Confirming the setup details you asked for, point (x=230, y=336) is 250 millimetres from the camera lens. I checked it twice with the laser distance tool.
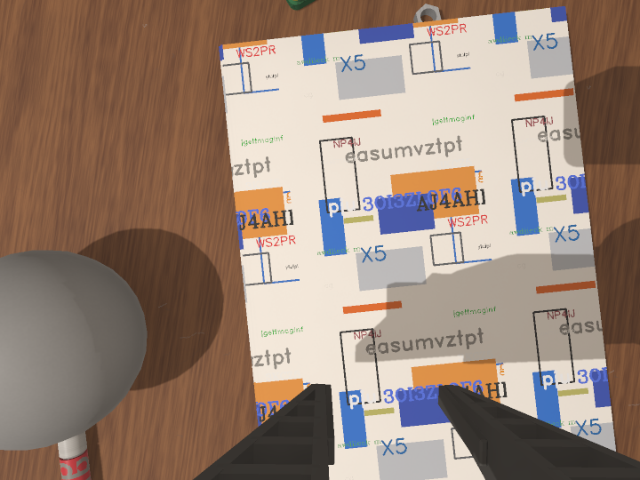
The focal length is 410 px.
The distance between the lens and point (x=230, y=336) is 250 millimetres.
